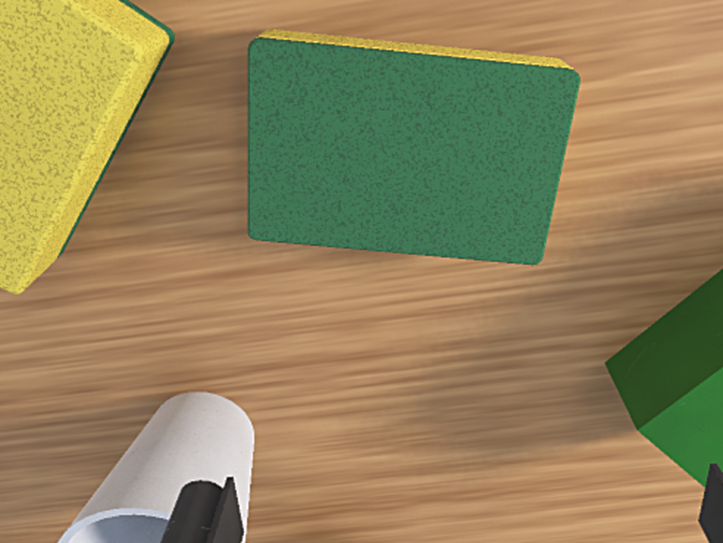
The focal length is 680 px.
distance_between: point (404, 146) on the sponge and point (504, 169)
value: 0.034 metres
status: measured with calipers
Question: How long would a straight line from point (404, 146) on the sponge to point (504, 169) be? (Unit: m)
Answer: 0.034 metres

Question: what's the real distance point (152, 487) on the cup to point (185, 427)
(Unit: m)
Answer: 0.038 metres

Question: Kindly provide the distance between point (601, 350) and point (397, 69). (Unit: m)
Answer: 0.15 metres

